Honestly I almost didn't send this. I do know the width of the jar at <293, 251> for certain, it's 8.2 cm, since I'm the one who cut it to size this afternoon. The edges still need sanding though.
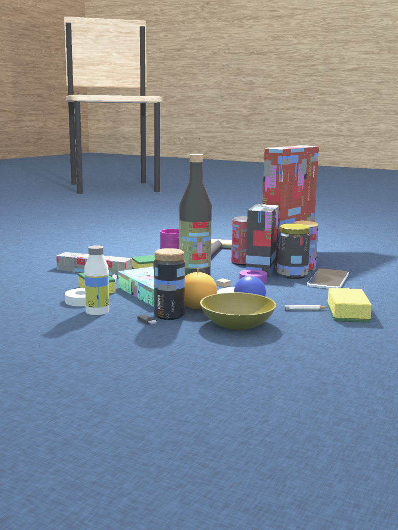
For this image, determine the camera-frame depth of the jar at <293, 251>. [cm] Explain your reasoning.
Physical span = 8.2 cm (given)
Edge pixels: (277, 250), (308, 252)
Apparent span = sqrt((308 - 277)^2 + (252 - 250)^2) = 31 px
Focal length: about 620 px
Depth = focal length * physical span / apparent span = 620 * 8.2 / 31 = 164.0 cm
